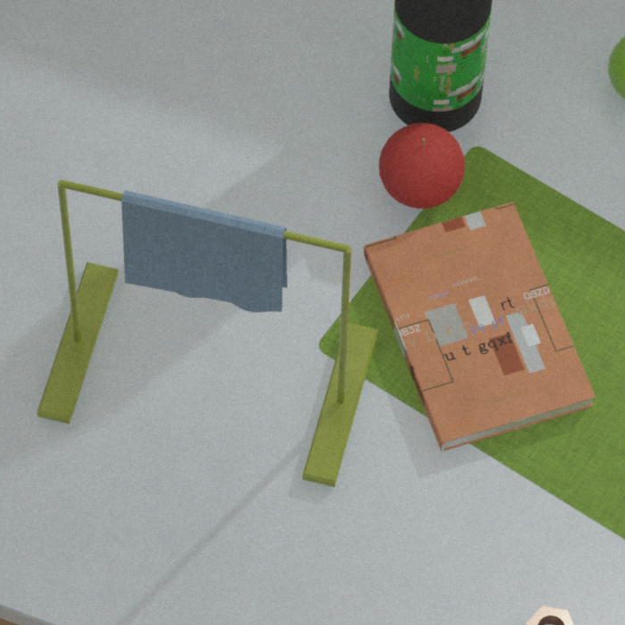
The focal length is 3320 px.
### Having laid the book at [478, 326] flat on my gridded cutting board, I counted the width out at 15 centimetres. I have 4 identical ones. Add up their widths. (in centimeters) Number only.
60

